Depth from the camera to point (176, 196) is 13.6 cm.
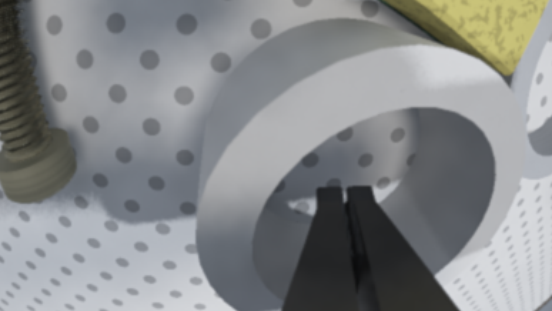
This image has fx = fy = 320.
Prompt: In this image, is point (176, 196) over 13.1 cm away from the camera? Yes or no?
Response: Yes

